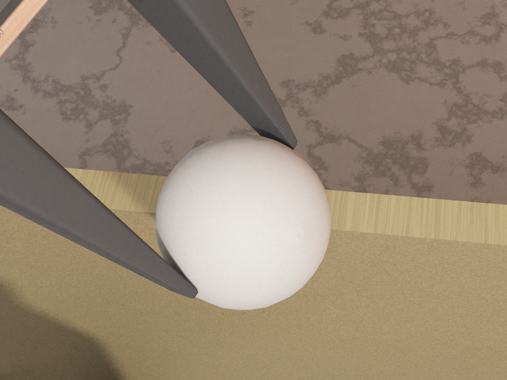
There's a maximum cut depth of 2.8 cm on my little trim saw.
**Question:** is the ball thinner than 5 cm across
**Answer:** No.

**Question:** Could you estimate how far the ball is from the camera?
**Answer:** Approximately 29.2 cm.

